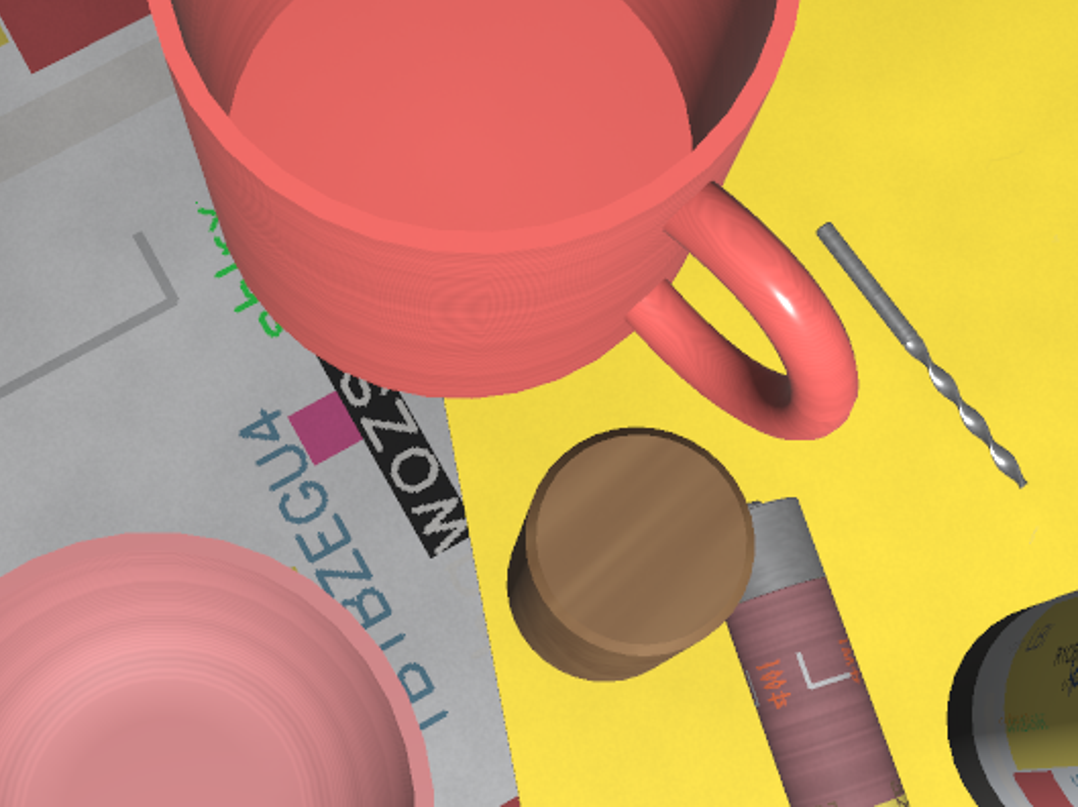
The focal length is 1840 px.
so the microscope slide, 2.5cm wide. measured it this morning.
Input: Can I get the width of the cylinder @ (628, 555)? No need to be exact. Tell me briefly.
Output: The cylinder @ (628, 555): about 3cm.
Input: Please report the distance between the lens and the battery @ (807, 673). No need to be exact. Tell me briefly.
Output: Approximately 30cm.
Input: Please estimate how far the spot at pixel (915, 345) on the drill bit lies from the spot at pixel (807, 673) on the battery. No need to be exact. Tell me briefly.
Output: Straight line: 7cm.
